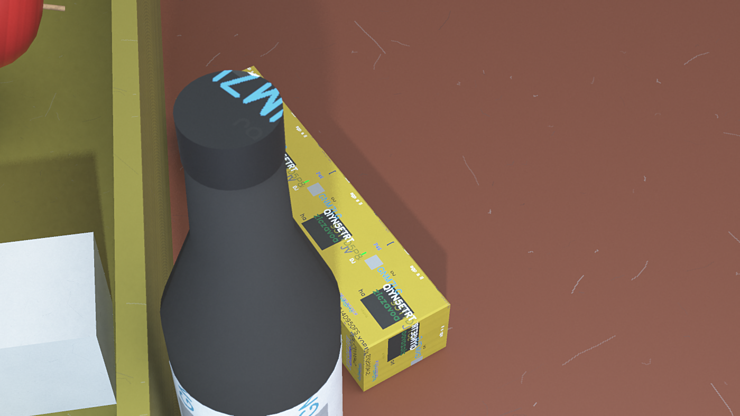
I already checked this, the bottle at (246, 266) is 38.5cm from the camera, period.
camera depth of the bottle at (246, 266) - 38.5cm
